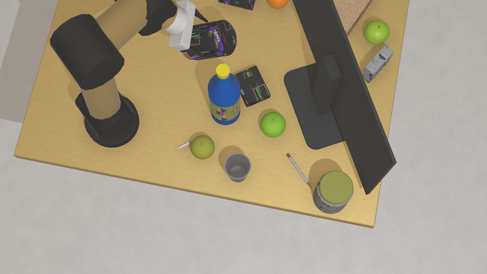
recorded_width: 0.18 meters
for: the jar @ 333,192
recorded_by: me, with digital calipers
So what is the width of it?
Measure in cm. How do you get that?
Actual size ~ 18.0 cm (given)
So the width is 18.0 cm.
